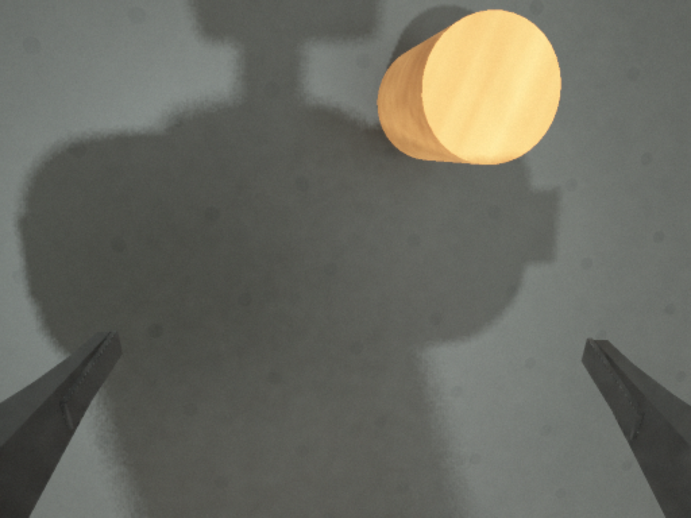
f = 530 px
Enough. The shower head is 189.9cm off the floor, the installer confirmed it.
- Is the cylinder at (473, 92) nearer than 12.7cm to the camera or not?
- yep
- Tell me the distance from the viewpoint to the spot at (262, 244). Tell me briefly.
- About 13.8cm from the camera.
